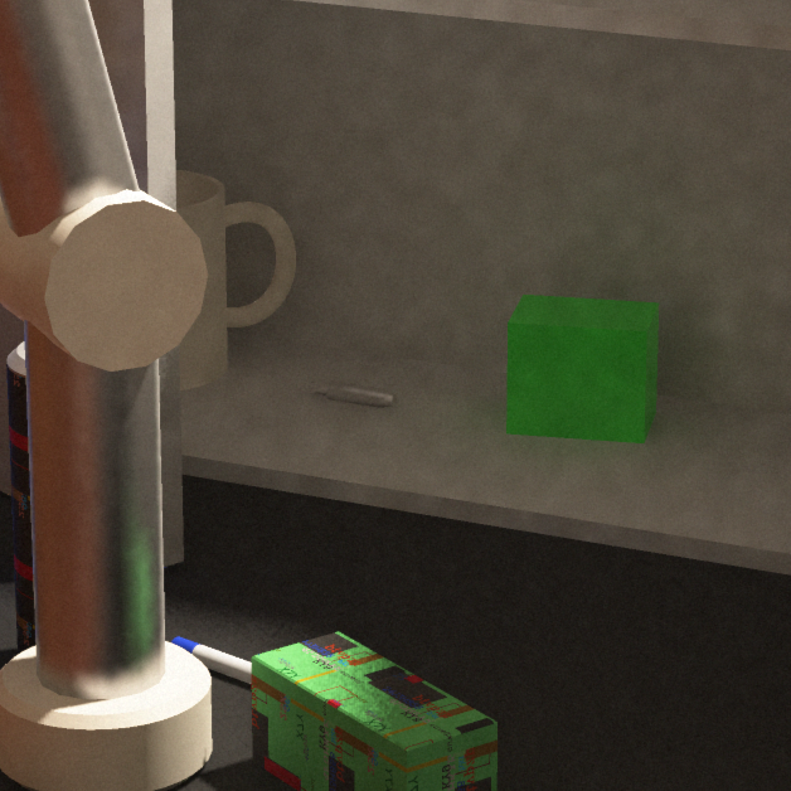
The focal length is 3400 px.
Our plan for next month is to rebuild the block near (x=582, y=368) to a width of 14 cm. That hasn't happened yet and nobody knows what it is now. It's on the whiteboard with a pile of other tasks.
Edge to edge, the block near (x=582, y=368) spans 7 cm.
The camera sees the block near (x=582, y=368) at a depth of 155 cm.
